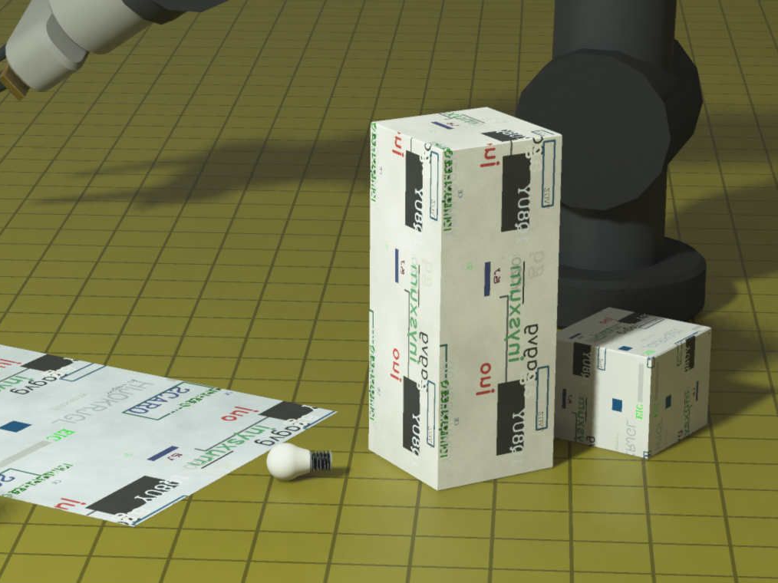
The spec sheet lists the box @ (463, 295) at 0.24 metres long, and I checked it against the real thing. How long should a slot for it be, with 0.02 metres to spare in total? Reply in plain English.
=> Going by the figure you gave, it's 0.26 metres.
